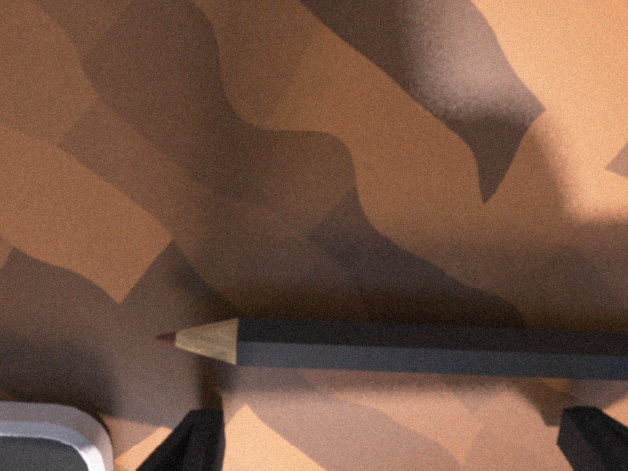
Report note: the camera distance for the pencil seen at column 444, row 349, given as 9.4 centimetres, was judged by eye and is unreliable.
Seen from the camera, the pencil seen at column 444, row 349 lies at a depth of 9.2 centimetres.
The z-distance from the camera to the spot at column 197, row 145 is 8.7 centimetres.
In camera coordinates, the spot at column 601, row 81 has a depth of 8.7 centimetres.
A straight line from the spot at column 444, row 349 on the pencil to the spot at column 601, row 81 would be 4.8 centimetres long.
